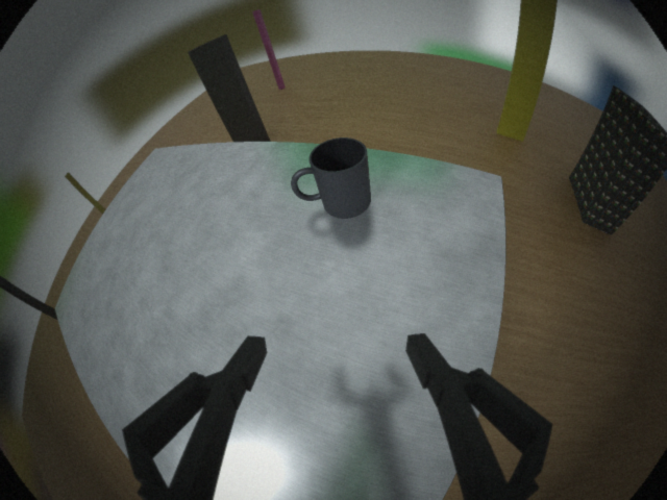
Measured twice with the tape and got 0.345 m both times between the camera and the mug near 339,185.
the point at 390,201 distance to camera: 0.416 m
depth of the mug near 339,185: 0.345 m
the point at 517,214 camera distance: 1.382 m
